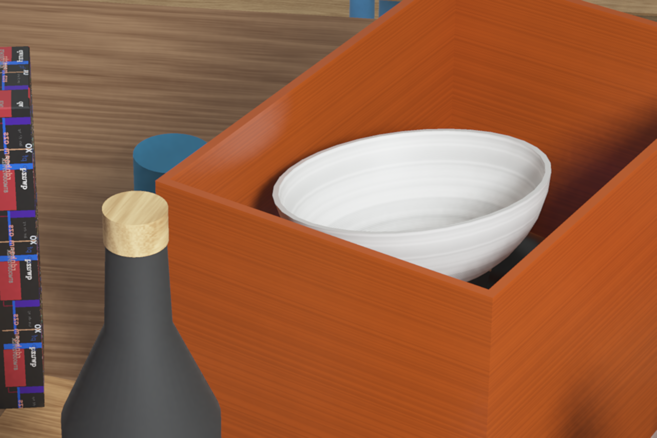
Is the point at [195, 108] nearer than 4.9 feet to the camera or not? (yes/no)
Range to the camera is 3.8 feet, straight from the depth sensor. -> yes
